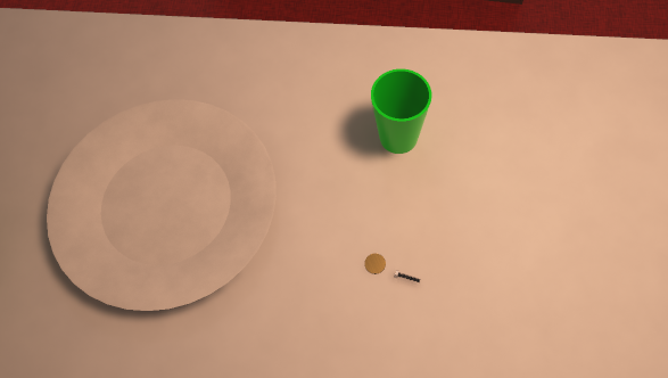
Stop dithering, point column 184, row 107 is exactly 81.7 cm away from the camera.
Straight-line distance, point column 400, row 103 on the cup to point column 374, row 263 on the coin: 18.9 cm.
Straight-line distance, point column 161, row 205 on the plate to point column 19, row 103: 24.1 cm.
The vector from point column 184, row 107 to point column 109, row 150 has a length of 10.1 cm.
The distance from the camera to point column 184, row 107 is 81.7 cm.
